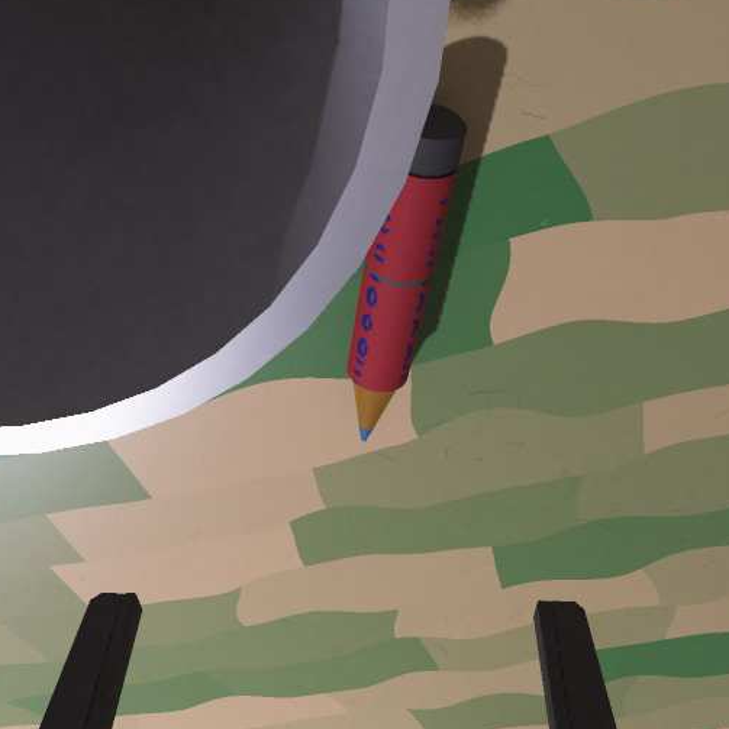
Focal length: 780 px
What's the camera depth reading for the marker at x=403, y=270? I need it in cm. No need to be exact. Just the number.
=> 17
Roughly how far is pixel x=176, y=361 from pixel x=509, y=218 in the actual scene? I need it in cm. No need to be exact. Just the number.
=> 13
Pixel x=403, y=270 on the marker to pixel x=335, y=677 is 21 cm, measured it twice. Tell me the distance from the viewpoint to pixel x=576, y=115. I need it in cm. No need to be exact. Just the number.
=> 16
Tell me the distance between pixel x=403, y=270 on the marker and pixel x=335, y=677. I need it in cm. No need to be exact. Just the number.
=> 21
